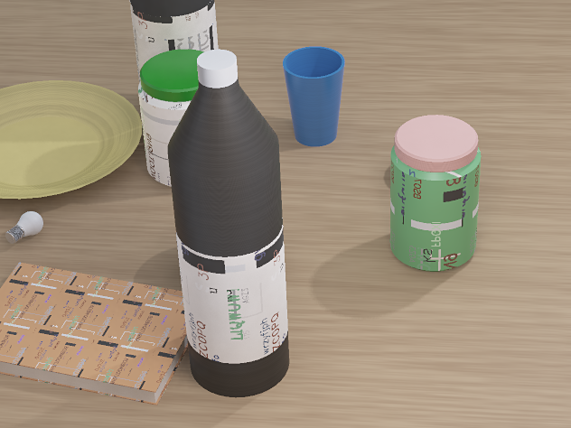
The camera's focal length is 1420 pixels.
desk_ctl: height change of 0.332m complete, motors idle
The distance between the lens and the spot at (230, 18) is 1.75m.
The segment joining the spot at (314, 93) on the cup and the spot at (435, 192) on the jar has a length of 0.239m.
